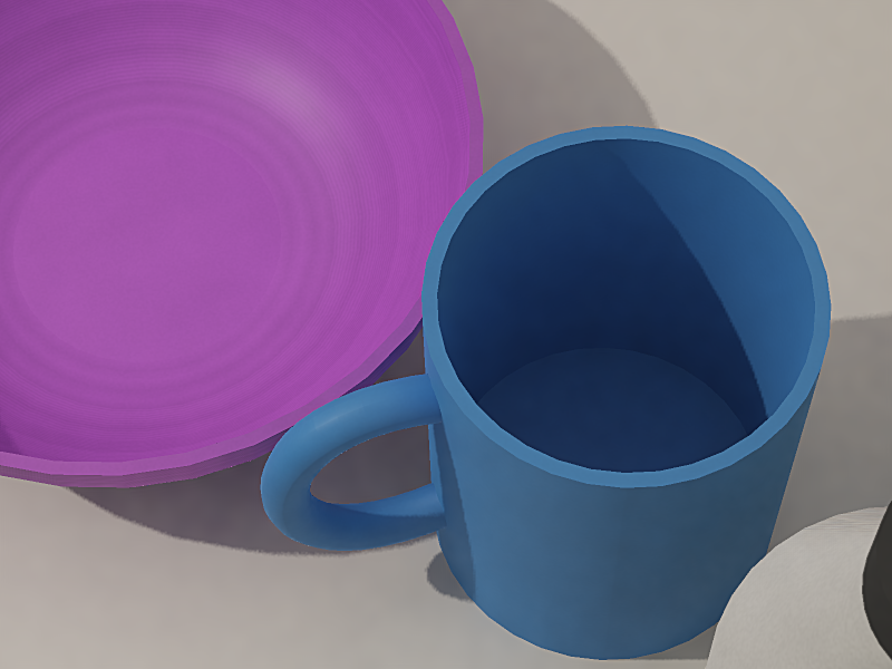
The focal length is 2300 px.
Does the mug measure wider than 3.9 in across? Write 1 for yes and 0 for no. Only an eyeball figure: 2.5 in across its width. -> 0
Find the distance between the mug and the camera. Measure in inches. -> 20.9 in
